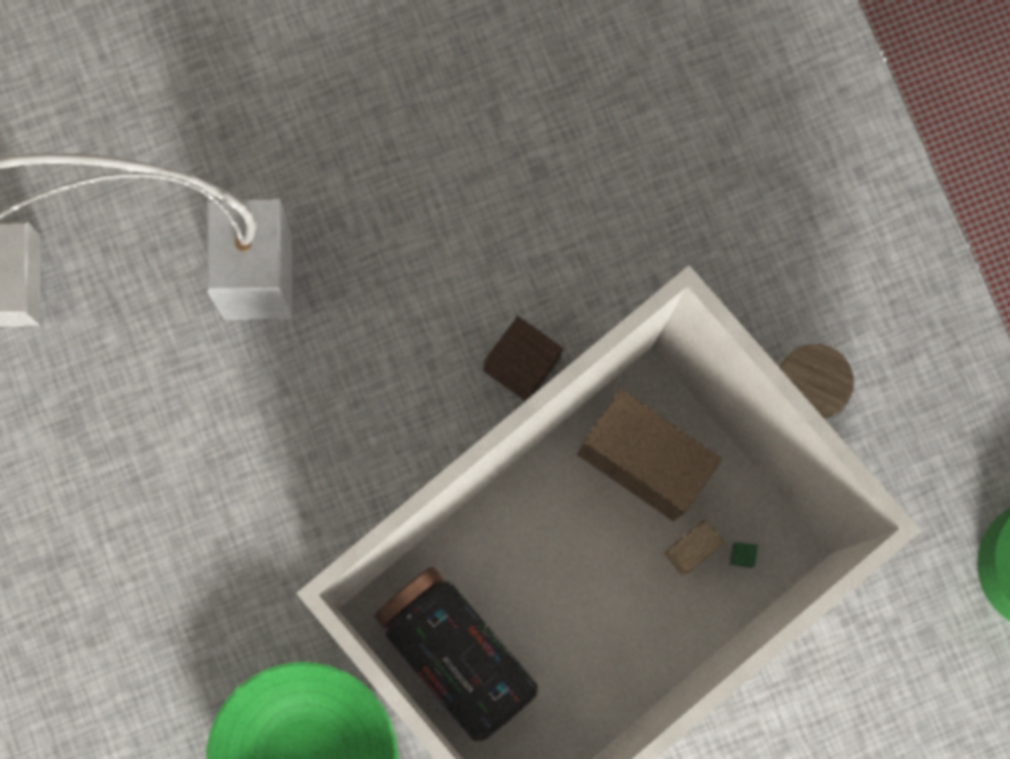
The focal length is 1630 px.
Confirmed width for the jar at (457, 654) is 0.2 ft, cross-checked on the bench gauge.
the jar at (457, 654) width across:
0.2 ft.
